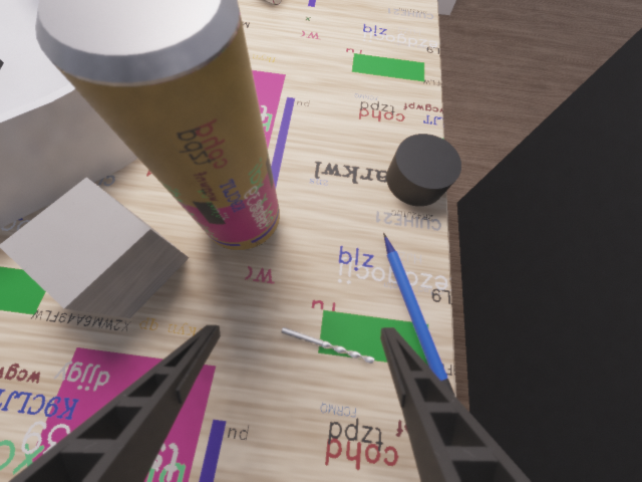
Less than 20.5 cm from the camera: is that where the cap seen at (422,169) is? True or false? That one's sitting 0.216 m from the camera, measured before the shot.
False

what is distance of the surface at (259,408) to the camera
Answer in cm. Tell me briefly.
17.8 cm from the camera.

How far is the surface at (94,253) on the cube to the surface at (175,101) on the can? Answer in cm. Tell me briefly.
It comes to 11.6 cm.

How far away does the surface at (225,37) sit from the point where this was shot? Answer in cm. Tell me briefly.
The depth is 8.3 cm.

